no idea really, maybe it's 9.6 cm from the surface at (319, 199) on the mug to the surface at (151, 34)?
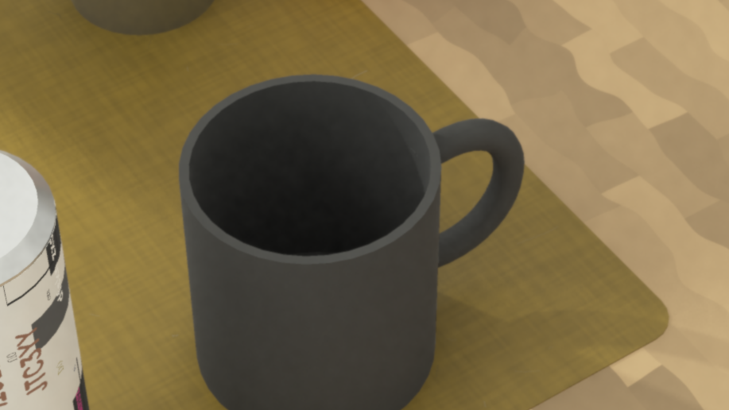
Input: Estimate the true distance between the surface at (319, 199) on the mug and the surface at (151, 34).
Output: They're about 13.1 cm apart.
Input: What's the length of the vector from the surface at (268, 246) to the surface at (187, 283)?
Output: It comes to 3 cm.
